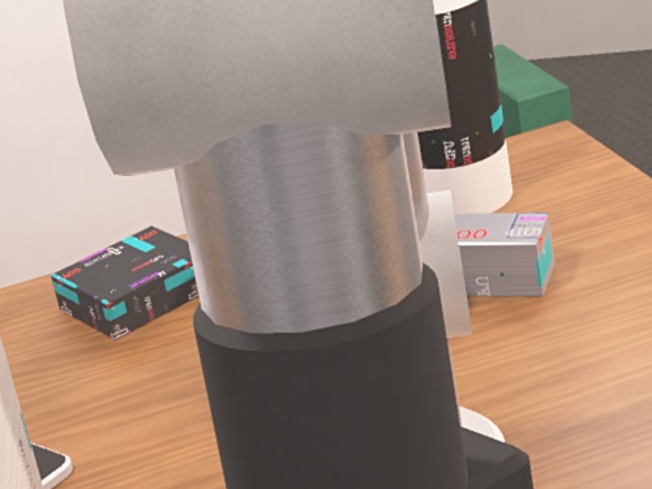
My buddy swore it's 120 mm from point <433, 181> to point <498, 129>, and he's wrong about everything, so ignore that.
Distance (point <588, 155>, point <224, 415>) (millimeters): 826
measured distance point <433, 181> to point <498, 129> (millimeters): 57
